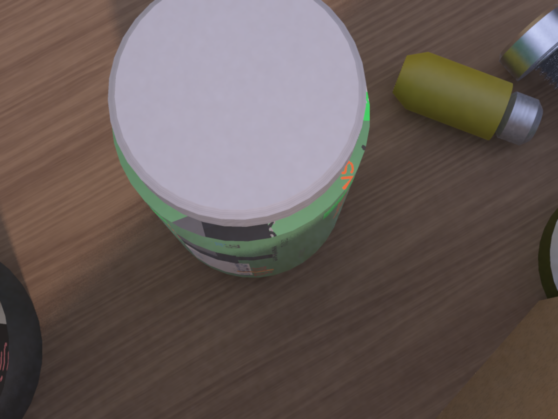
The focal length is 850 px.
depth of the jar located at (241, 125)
7.9 inches

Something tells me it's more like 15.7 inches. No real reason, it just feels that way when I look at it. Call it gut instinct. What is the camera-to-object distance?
7.9 inches

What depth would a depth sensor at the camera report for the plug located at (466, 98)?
12.2 inches

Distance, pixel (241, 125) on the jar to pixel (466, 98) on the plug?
5.3 inches

